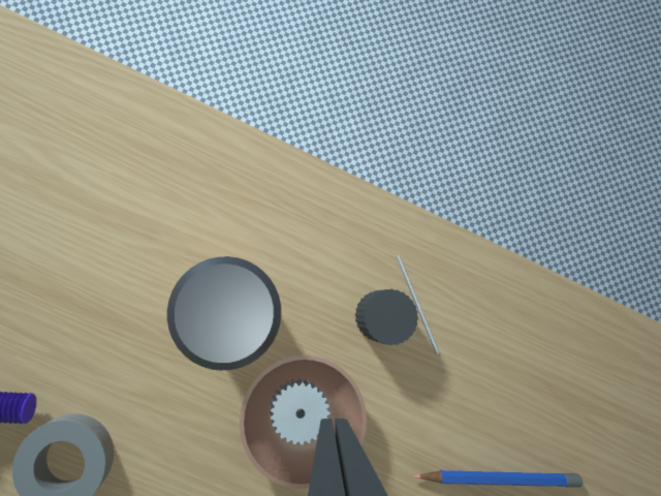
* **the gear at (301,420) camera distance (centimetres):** 31
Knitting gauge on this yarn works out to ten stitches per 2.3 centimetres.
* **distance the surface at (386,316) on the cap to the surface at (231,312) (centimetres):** 15
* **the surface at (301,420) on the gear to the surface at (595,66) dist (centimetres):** 172
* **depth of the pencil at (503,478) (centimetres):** 34
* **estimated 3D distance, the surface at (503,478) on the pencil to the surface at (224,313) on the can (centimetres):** 27
